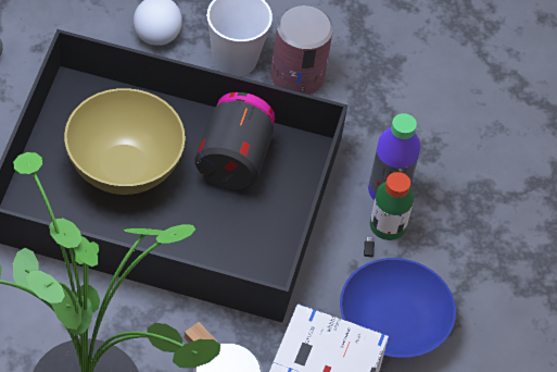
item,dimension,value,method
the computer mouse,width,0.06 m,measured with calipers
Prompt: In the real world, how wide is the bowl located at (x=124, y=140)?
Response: 0.15 m

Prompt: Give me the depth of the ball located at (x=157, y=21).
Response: 2.55 m

